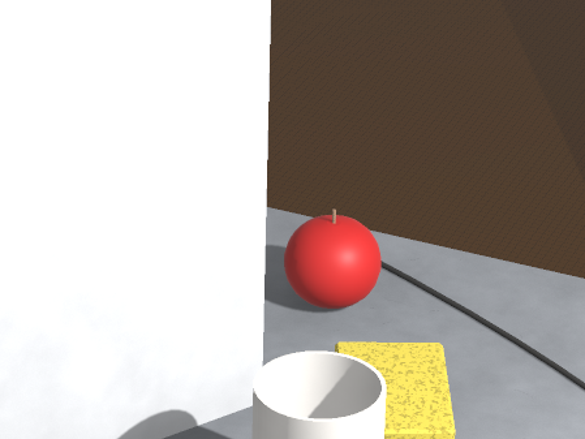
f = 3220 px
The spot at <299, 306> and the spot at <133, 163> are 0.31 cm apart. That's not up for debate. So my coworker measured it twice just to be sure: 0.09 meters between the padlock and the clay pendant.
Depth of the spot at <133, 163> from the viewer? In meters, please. 2.03 meters
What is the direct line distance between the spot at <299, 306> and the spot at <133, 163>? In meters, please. That 0.31 cm doesn't fit this picture. I'd estimate 0.31 meters.
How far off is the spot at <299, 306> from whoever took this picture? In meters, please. 2.3 meters
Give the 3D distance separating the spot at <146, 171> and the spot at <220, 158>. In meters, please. 0.06 meters
